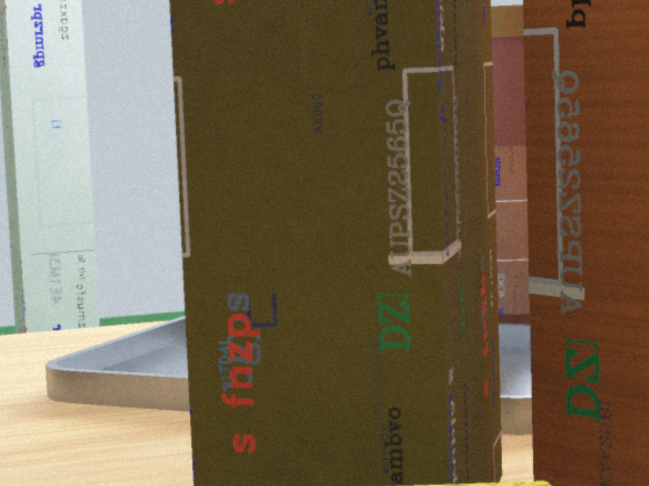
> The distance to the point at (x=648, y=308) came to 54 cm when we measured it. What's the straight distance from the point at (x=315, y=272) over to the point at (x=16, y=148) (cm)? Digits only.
196.8
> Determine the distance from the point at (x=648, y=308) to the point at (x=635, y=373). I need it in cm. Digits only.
2.5
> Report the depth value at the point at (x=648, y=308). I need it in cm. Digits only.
54
